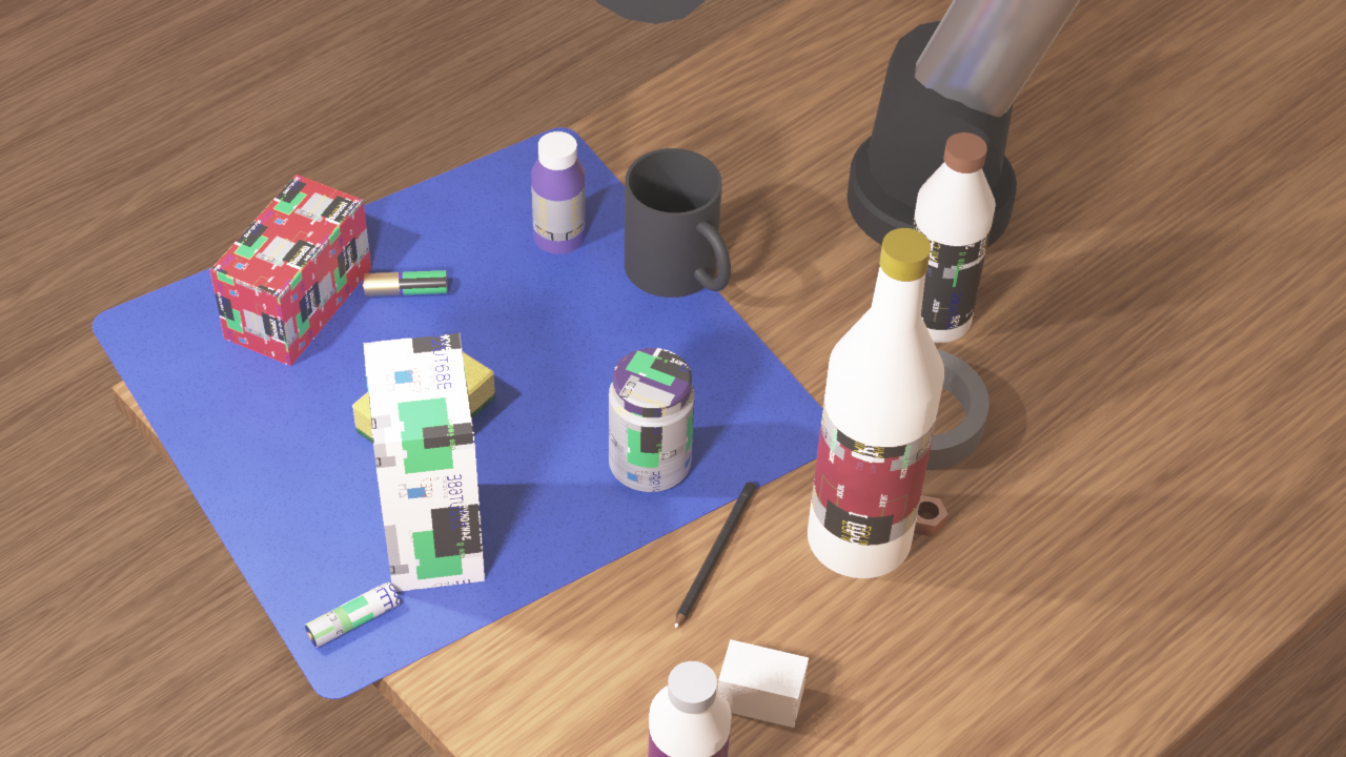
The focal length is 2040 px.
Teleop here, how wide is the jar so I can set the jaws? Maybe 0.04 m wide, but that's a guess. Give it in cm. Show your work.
Depth ~ 145.2 cm
Opposite edges: (609, 420), (692, 420)
Span in pixels = 692 - 609 = 83 px
Actual span = depth * span in pixels / focal length = 145.2 * 83 / 2040 = 5.9 cm
